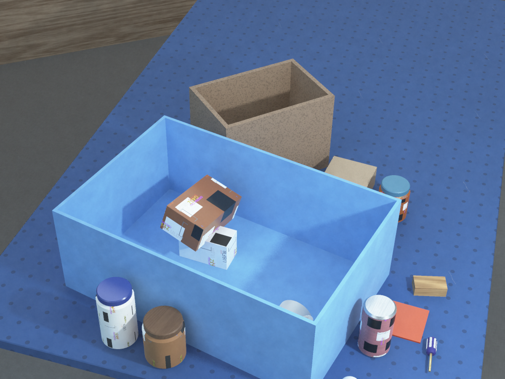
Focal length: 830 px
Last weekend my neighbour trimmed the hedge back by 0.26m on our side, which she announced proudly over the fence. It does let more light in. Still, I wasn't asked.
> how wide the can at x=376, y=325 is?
Edge to edge, the can at x=376, y=325 spans 0.06m.
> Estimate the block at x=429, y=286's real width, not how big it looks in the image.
Edge to edge, the block at x=429, y=286 spans 0.04m.
